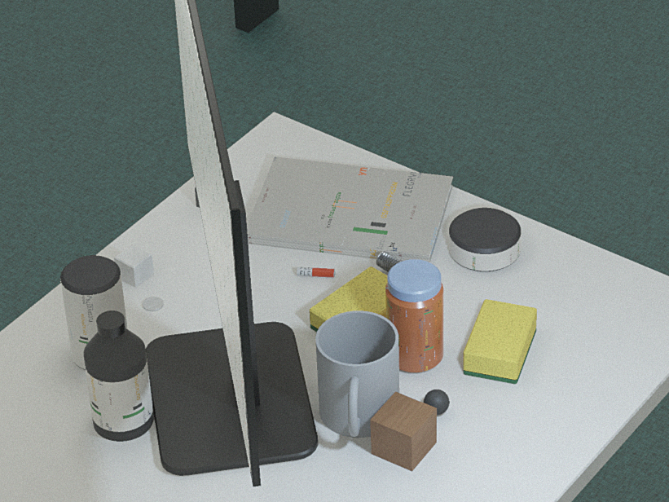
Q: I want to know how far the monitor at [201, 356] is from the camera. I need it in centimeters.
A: 252
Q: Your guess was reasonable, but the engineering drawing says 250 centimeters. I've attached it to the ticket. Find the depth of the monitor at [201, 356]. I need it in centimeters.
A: 250
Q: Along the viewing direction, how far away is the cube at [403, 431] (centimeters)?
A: 234
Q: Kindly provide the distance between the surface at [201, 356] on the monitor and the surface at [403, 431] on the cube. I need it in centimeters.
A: 28
